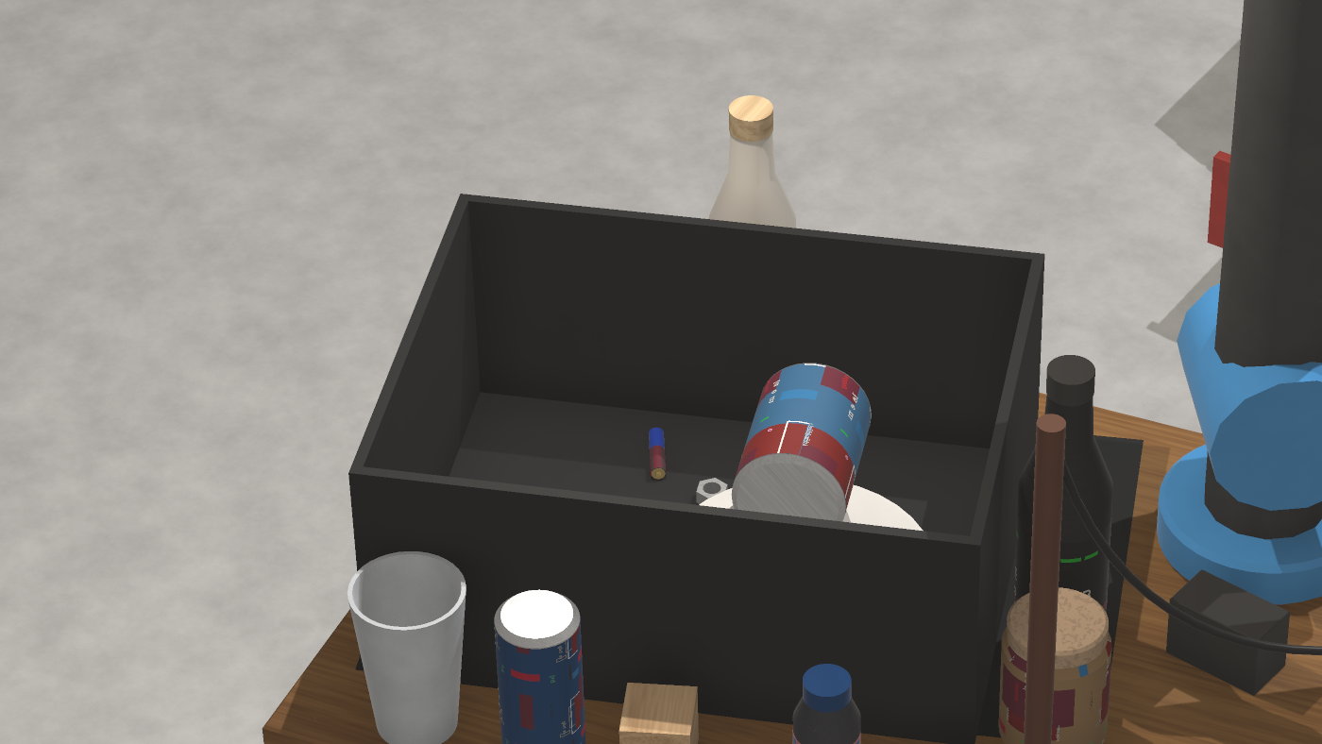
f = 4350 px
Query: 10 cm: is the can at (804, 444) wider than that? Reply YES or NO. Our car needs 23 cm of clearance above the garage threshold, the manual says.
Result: NO
